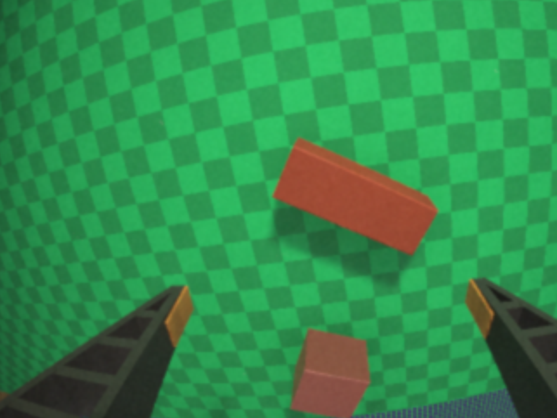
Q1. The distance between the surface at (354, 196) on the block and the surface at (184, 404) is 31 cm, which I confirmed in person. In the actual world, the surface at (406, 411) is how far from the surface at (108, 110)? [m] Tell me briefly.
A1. 2.176 meters

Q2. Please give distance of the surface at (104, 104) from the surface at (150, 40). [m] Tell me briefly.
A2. Straight line: 0.06 meters.

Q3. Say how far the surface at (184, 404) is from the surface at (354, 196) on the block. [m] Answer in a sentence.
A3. It's 0.31 meters, as stated.

